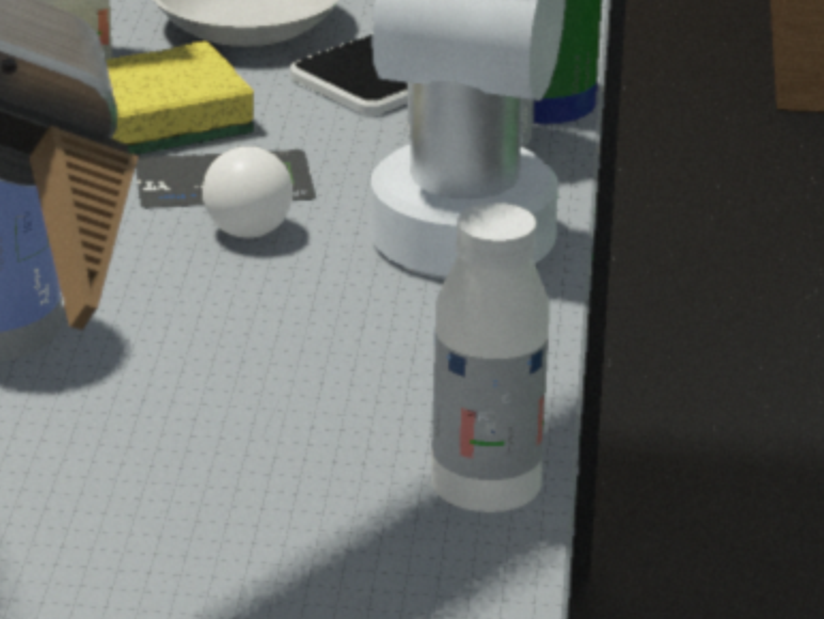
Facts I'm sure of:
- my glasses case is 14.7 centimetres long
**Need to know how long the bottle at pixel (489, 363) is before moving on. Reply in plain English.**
About 12.6 centimetres, I think.

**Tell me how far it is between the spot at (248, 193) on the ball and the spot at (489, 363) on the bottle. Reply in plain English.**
I get 24 centimetres.

